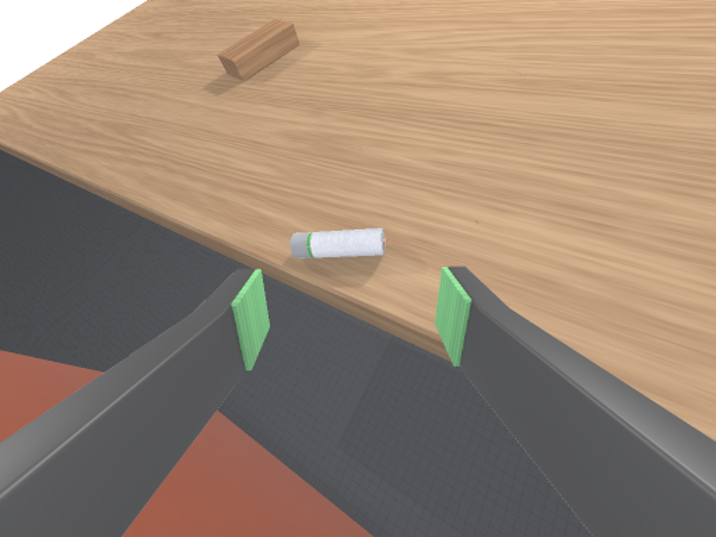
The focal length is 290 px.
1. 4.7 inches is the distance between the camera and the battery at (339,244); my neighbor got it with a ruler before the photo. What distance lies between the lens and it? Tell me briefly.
That's 4.7 inches.
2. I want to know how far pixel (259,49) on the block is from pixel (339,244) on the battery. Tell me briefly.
I get 8.4 inches.
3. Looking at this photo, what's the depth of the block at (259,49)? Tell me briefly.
The camera is 9.1 inches from the block at (259,49).
